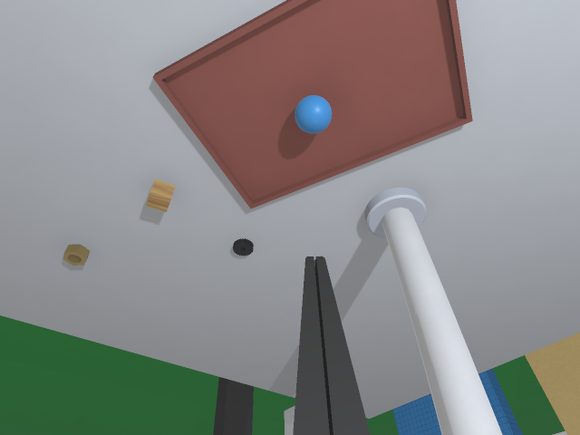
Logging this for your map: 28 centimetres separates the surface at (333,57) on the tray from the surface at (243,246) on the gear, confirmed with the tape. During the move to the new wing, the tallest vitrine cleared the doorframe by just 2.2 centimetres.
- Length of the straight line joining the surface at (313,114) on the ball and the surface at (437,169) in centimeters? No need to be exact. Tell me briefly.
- It comes to 19 centimetres.
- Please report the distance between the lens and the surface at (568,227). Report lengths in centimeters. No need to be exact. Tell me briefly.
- The depth is 53 centimetres.
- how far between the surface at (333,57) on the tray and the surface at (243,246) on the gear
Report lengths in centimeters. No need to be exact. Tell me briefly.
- It comes to 28 centimetres.
